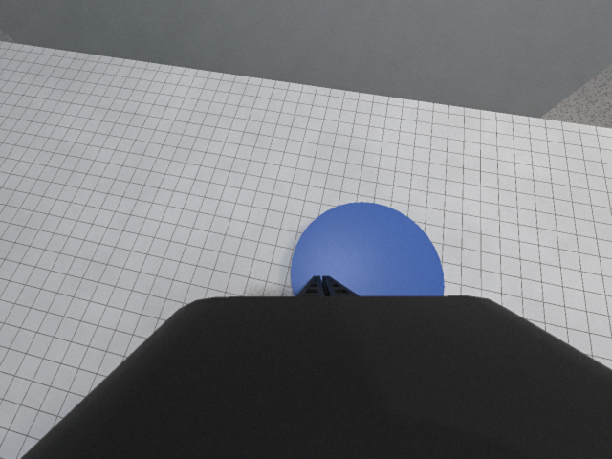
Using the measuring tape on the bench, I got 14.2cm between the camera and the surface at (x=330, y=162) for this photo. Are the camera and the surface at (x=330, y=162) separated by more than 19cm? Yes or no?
No.
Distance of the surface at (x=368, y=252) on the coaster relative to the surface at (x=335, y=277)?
2.4cm.
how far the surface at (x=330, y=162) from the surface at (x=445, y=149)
7.9cm.
